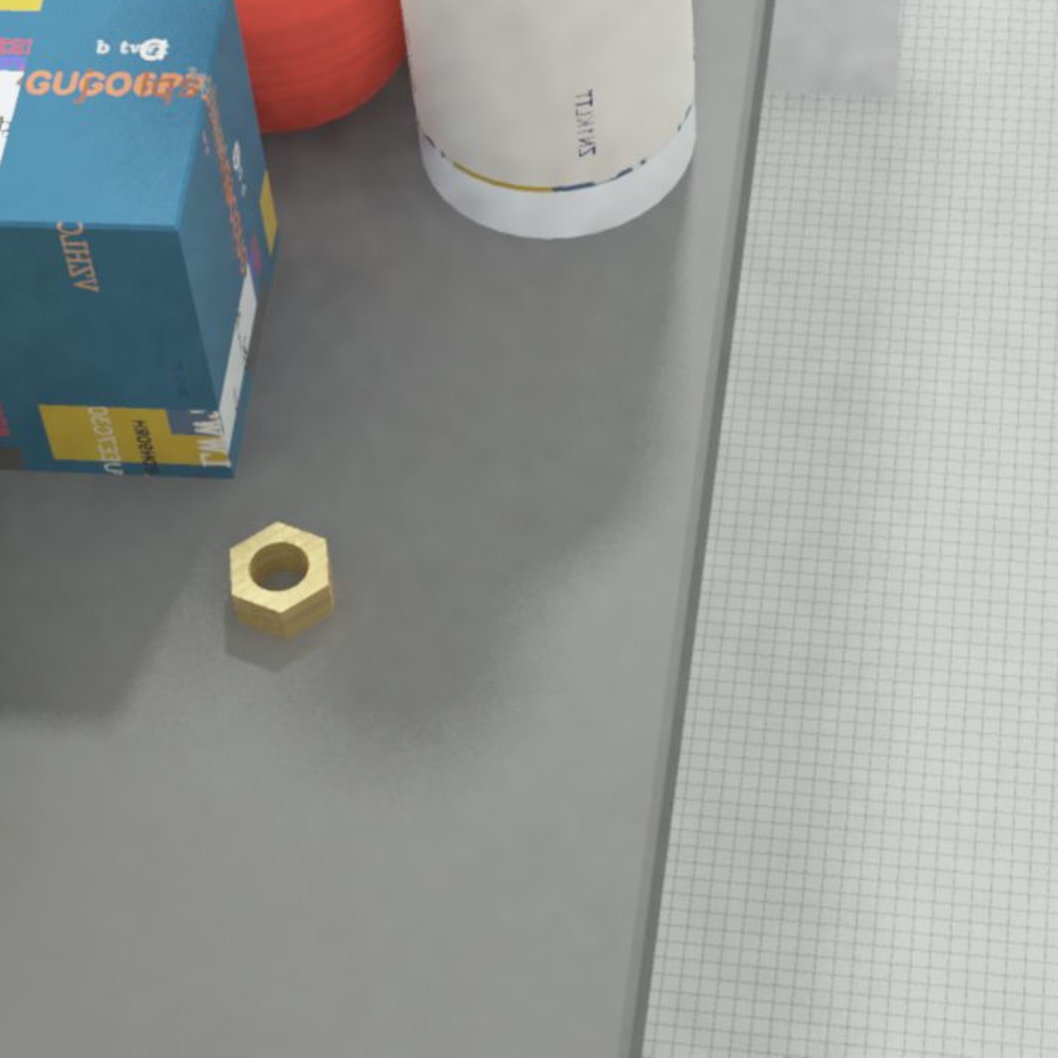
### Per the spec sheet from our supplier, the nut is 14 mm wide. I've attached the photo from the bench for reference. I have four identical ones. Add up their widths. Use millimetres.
56

